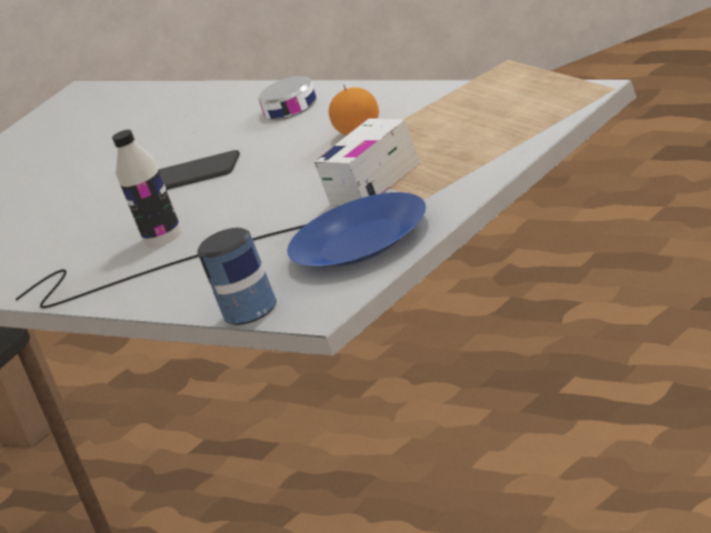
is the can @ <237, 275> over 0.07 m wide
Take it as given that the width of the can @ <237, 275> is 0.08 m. yes
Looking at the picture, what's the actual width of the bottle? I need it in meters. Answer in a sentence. Width-wise, the bottle comes in at 0.06 m.
